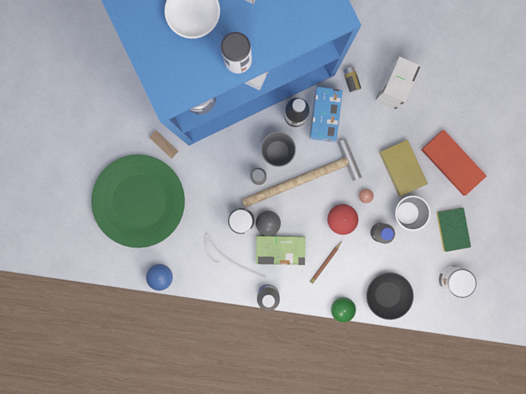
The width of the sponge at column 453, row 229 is 7 cm.
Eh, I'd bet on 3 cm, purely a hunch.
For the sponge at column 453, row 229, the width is 7 cm.
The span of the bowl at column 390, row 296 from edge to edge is 12 cm.
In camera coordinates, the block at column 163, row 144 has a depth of 216 cm.
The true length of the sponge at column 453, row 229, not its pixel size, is 10 cm.
